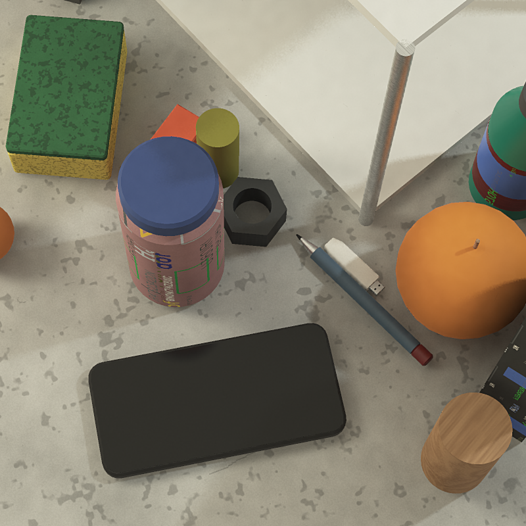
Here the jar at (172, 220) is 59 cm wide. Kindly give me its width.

I think there's been a mix-up: it looks like 59 mm, not 59 cm.

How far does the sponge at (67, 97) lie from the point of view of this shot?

approximately 885 mm

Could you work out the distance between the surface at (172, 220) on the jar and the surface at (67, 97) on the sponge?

approximately 174 mm

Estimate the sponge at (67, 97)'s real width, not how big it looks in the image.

approximately 68 mm

